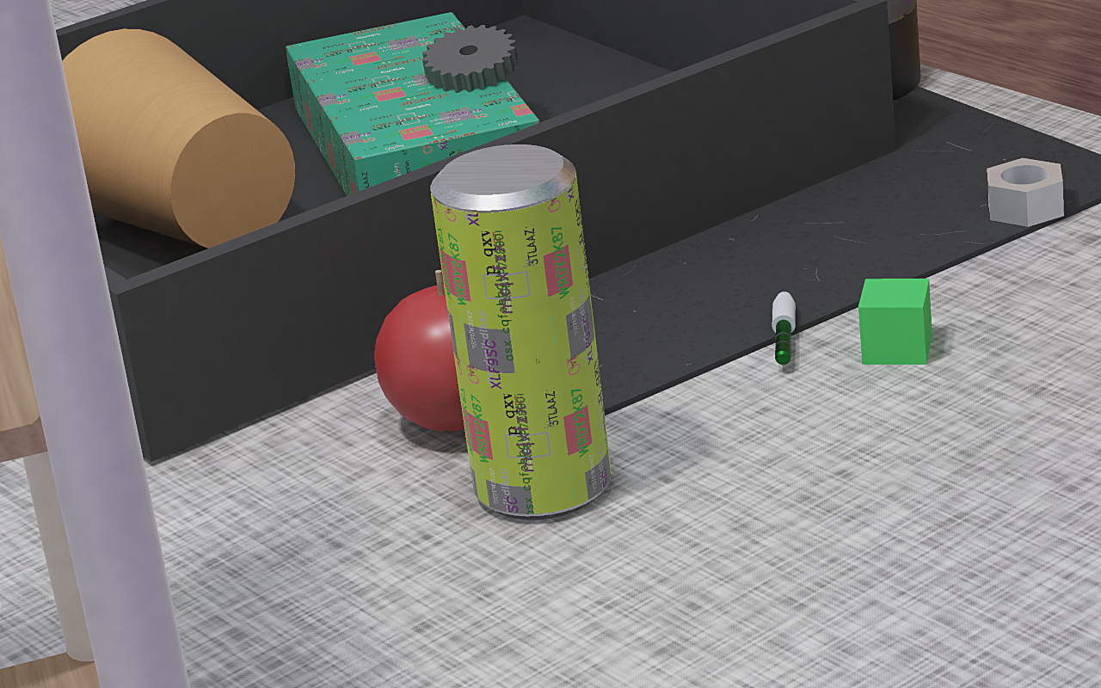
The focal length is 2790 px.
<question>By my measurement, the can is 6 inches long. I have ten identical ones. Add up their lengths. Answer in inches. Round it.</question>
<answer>That comes to 60 inches.</answer>
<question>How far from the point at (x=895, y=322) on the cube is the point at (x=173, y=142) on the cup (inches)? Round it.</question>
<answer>A straight line from the point at (x=173, y=142) on the cup to the point at (x=895, y=322) on the cube would be 14 inches long.</answer>
